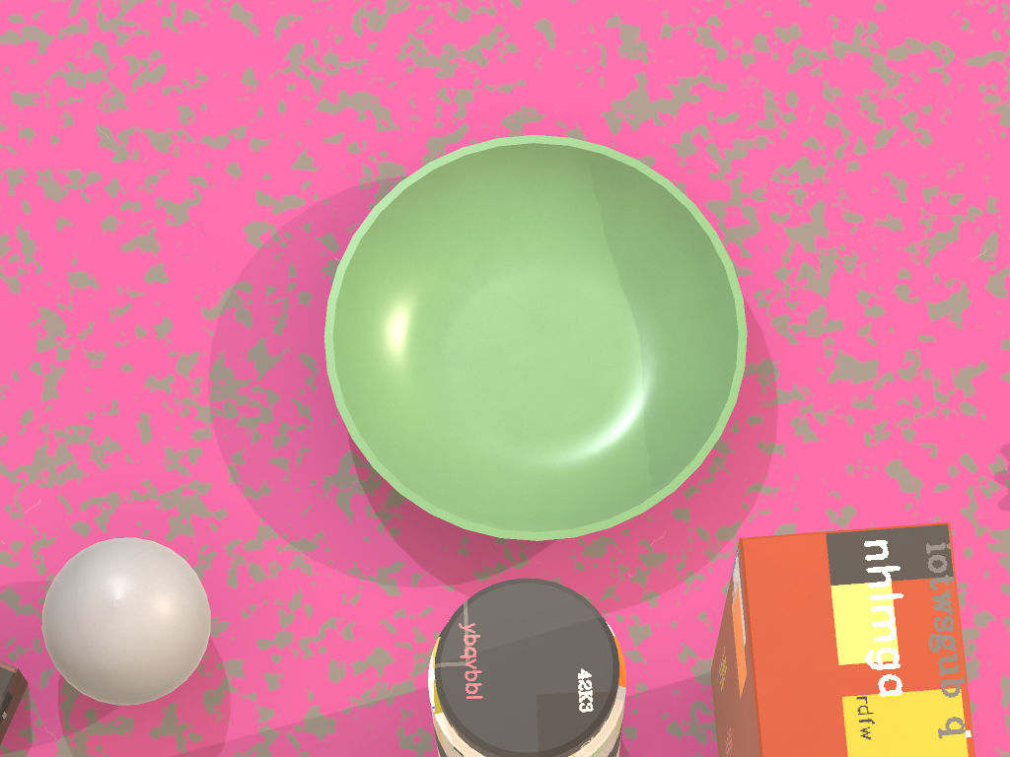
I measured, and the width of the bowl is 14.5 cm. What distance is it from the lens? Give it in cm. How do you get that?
True size = 14.5 cm (given)
Edges: (331, 286), (739, 388)
Apparent size = √((739 - 331)² + (388 - 286)²) = 421 px
Focal length ≈ 3850 px
Distance = focal length · true size / apparent size = 3850 · 14.5 / 421 = 132.6 cm
